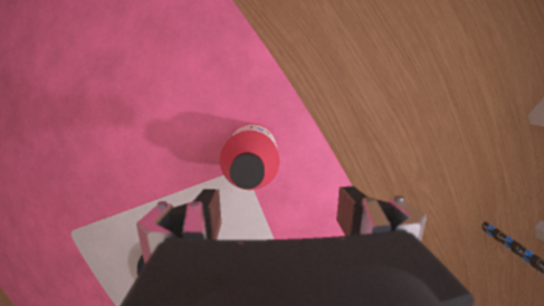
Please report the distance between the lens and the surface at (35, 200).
roughly 359 mm
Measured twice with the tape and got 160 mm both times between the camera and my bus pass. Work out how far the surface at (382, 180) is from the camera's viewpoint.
roughly 1177 mm
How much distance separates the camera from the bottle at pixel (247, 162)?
roughly 222 mm
